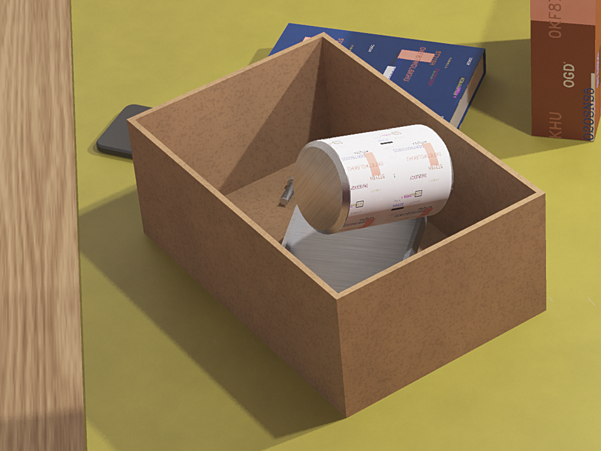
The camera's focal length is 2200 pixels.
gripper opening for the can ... 0.07 m
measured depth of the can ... 1.7 m
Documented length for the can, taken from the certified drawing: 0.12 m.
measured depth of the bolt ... 1.8 m
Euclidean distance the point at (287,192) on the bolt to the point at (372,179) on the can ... 0.21 m
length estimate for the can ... 0.12 m
